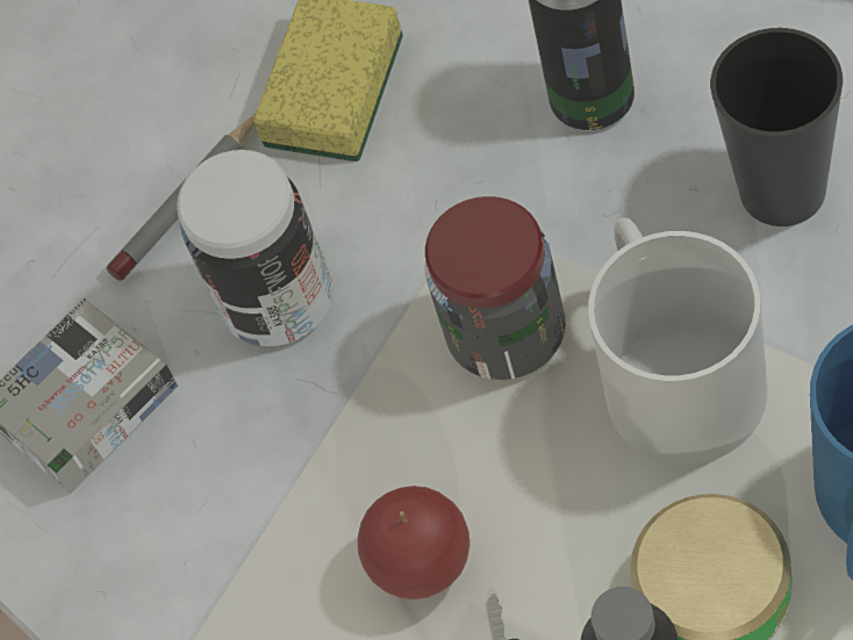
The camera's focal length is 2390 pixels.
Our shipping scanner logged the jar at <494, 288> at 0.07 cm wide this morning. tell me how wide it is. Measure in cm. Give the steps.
0.07 cm can't be right, so I'll go by the picture.
Distance ~ 132.1 cm
Opposite edges: (434, 303), (555, 272)
Size in pixels = sqrt((555 - 434)**2 + (303 - 272)**2) = 125 px
Physical size = distance * size in pixels / focal length = 132.1 * 125 / 2390 = 6.9 cm
